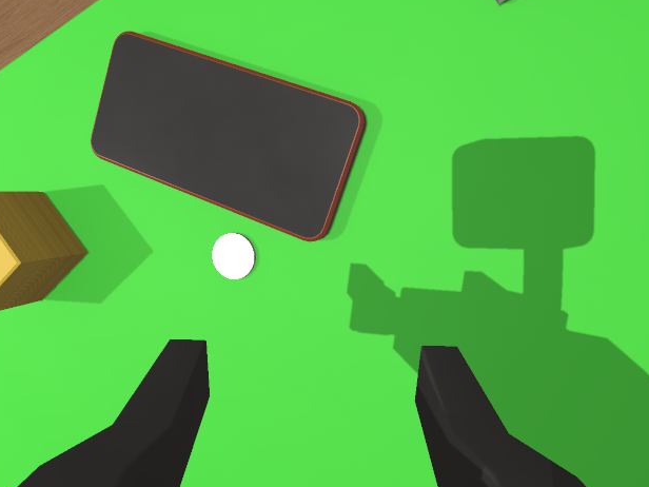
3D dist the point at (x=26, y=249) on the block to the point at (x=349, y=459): 0.194 m
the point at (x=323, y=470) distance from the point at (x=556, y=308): 0.14 m
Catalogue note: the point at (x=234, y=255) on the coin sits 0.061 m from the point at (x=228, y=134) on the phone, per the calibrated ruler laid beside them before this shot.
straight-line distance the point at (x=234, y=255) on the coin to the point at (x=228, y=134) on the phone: 0.061 m
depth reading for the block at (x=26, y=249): 0.247 m
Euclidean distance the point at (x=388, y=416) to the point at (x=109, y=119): 0.21 m
